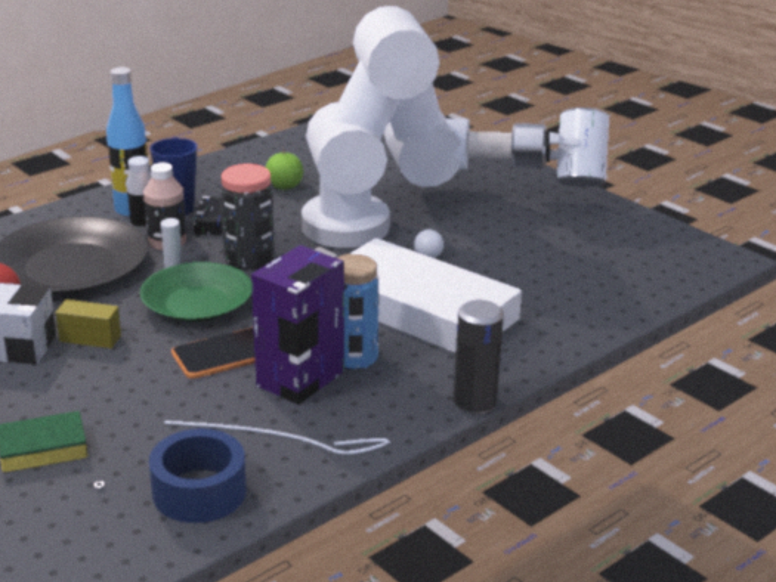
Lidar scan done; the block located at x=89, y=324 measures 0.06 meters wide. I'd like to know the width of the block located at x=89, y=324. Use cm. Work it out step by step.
Real size = 6.0 cm (your figure)
There's nothing to calculate: the width is 6.0 cm.
